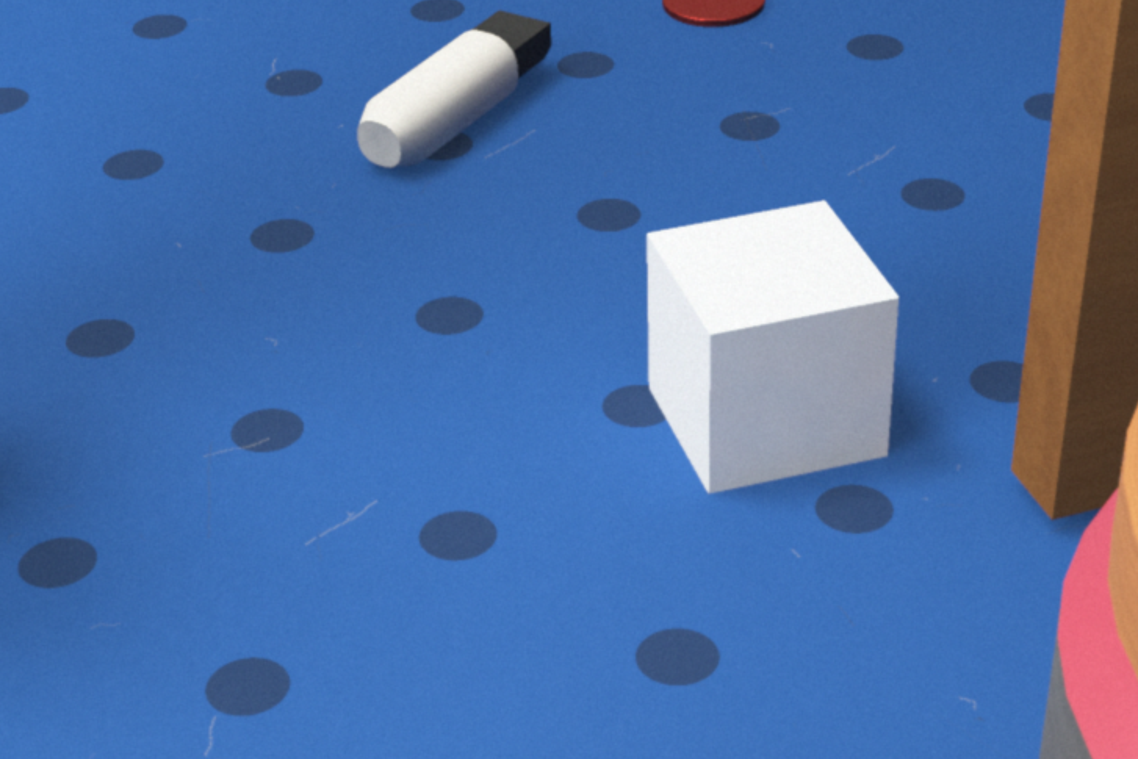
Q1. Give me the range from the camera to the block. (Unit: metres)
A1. It's 0.344 m away.

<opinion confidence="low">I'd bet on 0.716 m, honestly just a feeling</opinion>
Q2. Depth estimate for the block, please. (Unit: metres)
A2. Close to 0.344 m.

